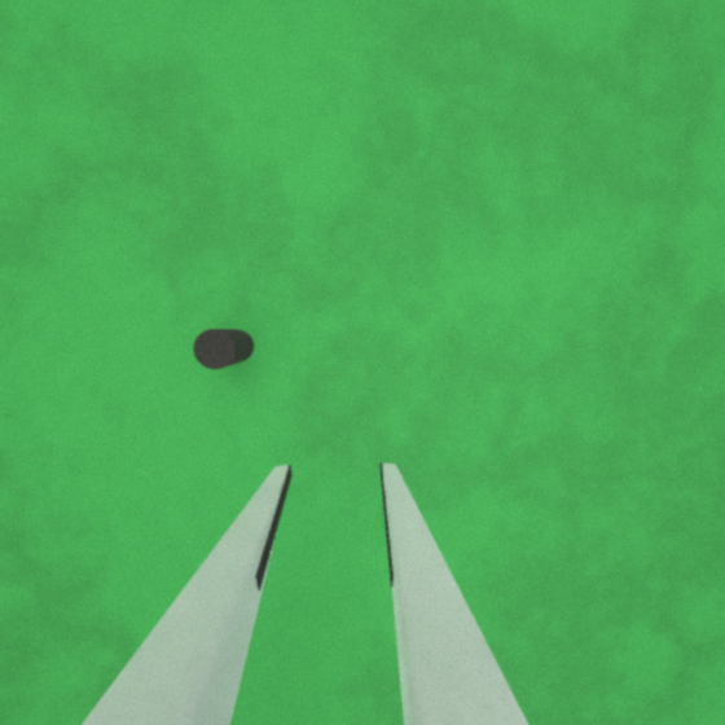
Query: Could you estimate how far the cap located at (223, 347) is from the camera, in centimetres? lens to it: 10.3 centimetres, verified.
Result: 10.3
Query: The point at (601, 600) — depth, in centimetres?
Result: 15.1
